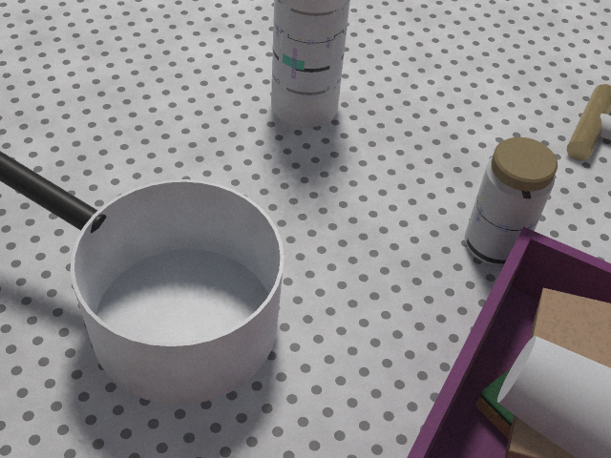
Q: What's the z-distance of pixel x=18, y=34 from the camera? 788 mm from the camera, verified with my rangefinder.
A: 788 mm, as you mentioned.
